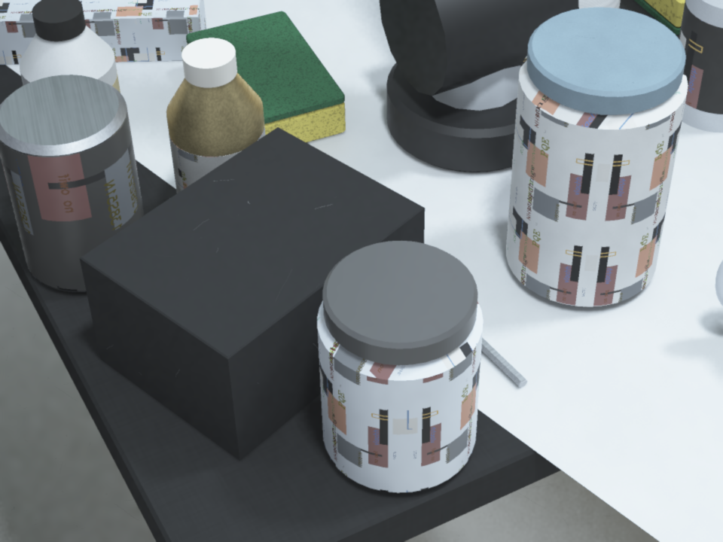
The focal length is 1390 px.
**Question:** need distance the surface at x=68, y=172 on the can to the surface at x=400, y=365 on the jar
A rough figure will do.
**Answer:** ~23 centimeters

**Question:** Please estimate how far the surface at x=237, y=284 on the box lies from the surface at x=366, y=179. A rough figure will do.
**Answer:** ~11 centimeters

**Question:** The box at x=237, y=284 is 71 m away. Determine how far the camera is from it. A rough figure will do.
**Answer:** About 71 centimeters, going by the photo. Is 71 m a typo?

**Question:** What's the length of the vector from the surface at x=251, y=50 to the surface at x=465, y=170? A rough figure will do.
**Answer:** ~18 centimeters

